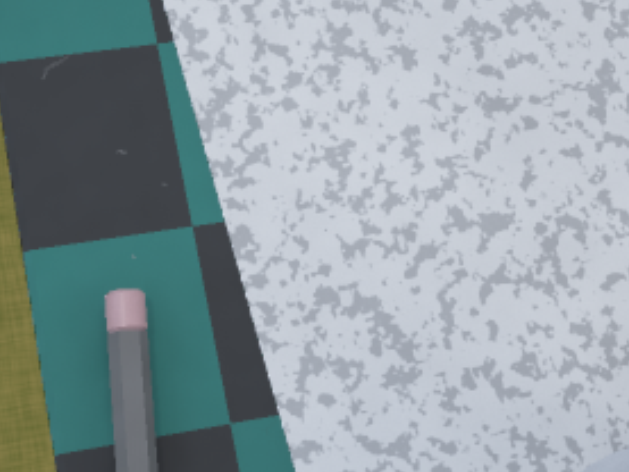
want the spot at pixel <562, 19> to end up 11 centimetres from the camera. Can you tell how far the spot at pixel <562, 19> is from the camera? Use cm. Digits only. 32.8
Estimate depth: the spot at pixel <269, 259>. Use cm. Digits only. 28.4
